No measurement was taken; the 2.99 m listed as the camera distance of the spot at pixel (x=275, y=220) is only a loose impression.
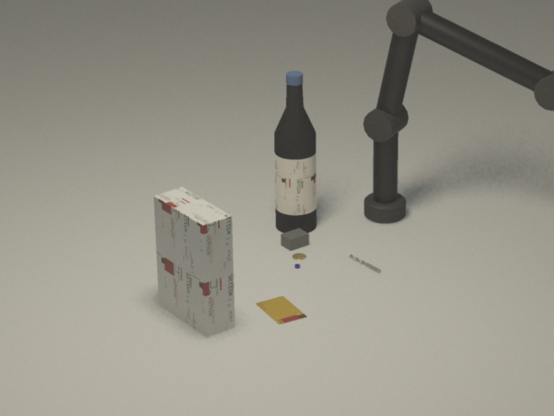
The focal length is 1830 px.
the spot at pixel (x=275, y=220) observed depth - 3.42 m
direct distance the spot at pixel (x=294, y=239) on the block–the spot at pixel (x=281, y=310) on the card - 0.23 m
